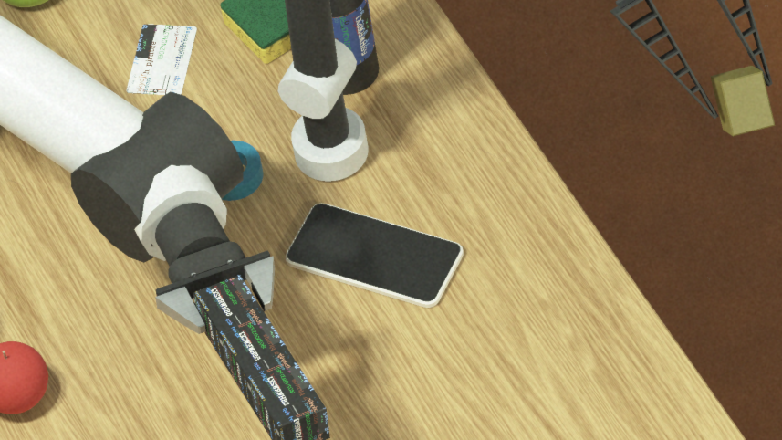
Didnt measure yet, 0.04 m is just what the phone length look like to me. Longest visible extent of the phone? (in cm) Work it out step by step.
Depth ≈ 380.9 cm
Opposite edges: (298, 231), (451, 278)
Size in the image = sqrt((451 - 298)^2 + (278 - 231)^2) = 160 px
Focal length ≈ 4120 px
Actual size = depth * size in the image / focal length = 380.9 * 160 / 4120 = 14.8 cm
